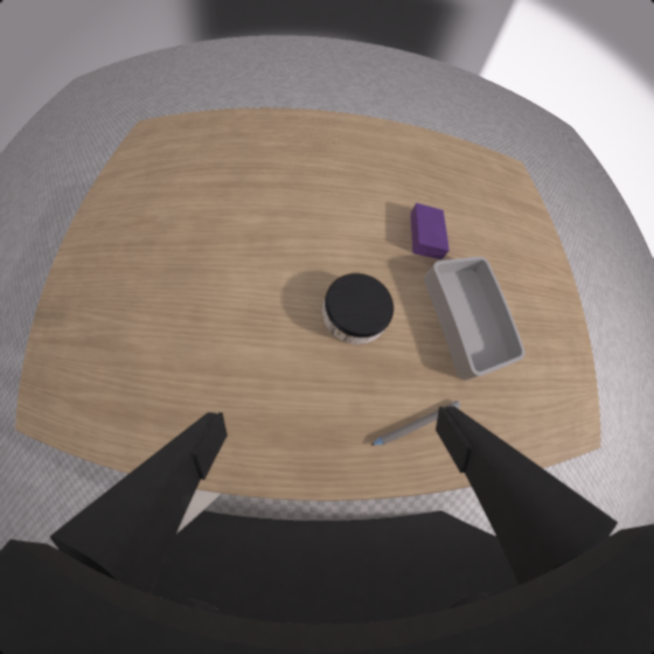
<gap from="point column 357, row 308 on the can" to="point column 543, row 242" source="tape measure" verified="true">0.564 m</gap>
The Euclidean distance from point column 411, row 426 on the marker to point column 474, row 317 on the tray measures 0.223 m.
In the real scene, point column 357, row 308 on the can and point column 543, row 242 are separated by 0.564 m, point to point.
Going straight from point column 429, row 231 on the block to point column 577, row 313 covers 0.44 m.
